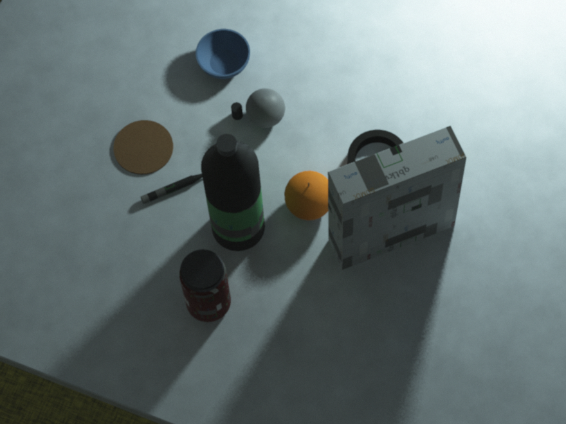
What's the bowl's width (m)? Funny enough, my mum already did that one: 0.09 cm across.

I think there's been a mix-up: it looks like 0.09 m, not 0.09 cm.

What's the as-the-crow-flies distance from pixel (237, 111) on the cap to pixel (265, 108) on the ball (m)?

0.06 m

